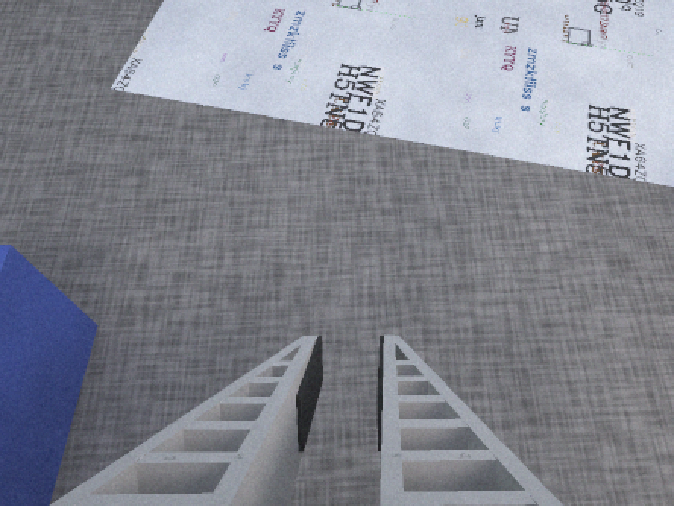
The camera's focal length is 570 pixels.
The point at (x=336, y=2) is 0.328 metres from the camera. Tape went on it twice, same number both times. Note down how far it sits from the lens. 0.328 metres
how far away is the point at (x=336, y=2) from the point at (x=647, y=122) Approximately 0.181 metres
